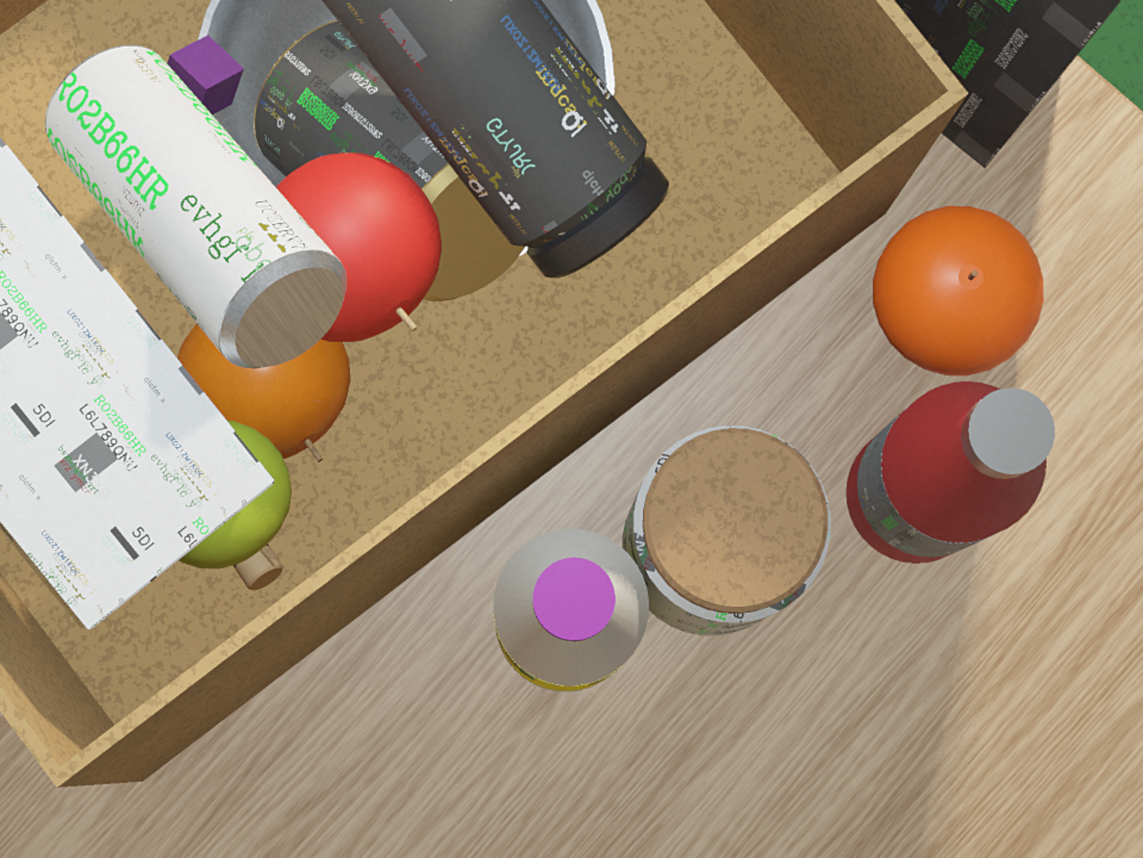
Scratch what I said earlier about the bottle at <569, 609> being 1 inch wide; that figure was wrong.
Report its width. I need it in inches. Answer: My estimate is 2.3 inches.
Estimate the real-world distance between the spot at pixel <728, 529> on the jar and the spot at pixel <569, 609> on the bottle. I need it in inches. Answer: They're about 2.9 inches apart.
